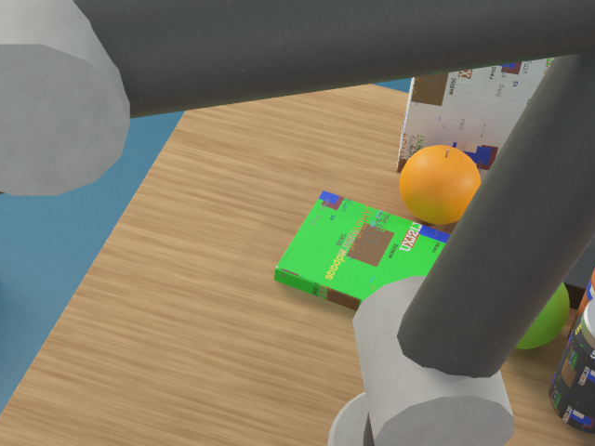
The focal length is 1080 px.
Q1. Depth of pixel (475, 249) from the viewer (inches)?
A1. 27.4 inches

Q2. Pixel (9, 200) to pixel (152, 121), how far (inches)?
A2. 16 inches

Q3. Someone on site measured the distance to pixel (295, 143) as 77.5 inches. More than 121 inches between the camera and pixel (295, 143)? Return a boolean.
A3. false

